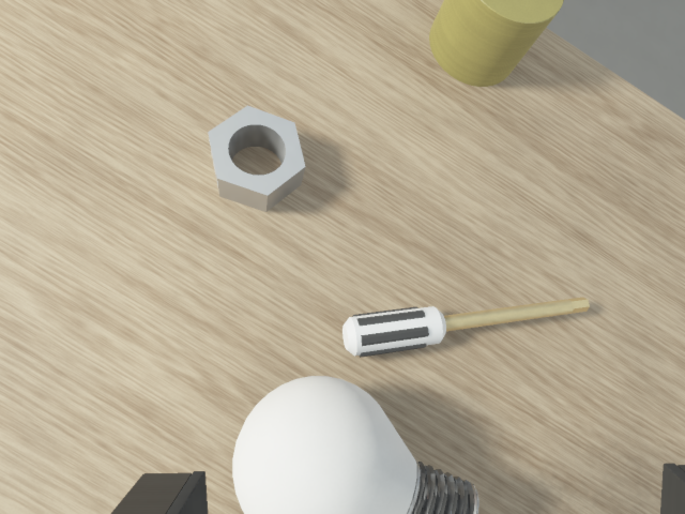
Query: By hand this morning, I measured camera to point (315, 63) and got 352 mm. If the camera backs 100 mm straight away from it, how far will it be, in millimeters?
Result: 452 mm
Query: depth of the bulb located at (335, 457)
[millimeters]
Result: 208 mm
